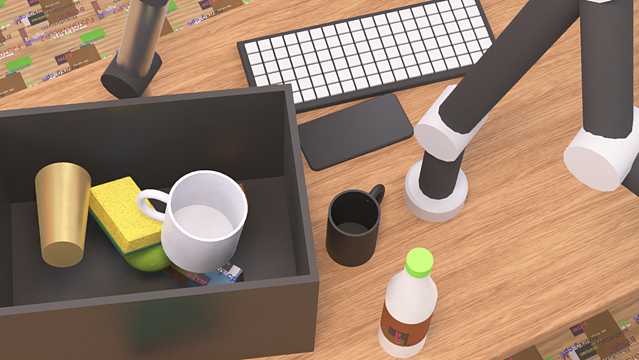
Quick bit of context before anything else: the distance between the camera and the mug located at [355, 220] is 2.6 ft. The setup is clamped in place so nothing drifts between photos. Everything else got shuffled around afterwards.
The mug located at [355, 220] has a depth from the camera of 2.6 ft.
